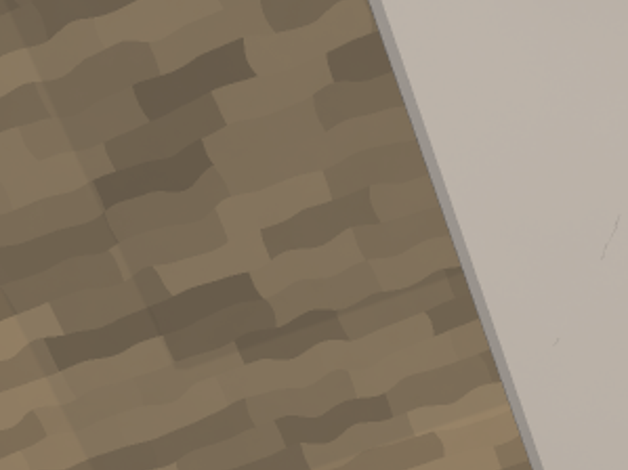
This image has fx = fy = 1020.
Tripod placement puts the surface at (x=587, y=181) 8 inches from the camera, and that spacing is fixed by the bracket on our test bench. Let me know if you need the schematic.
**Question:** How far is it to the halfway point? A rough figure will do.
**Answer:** 4 inches

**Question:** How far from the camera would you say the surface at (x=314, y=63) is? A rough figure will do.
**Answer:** 47 inches

